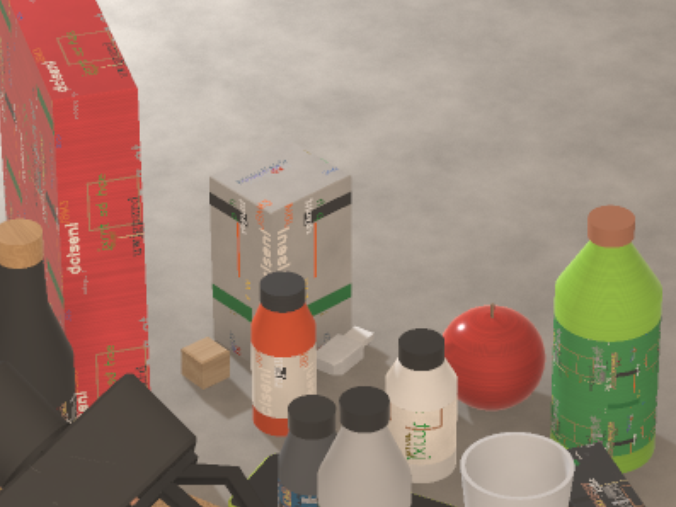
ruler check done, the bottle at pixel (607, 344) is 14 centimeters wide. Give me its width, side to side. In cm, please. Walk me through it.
Physical size ≈ 14.0 cm (given)
There's nothing to calculate: the width is 14.0 cm.
